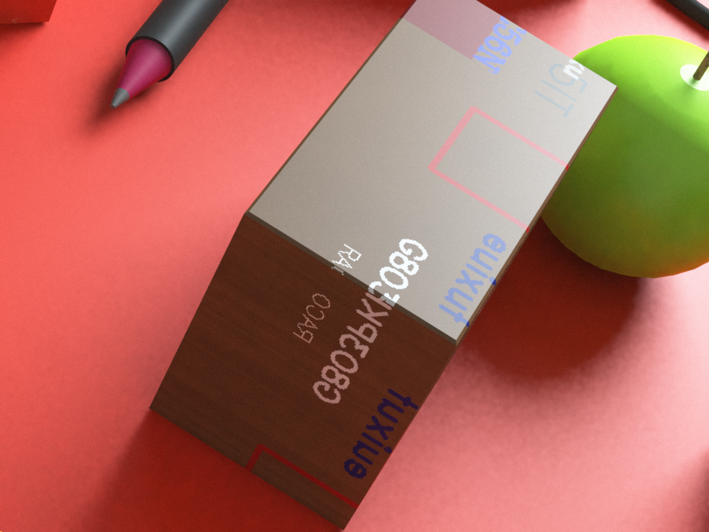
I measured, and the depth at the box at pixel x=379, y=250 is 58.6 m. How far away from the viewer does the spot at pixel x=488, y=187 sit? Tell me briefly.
Close to 61.6 cm.
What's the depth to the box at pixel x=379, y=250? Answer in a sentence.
About 58.6 cm, going by the photo. Is 58.6 m a typo?
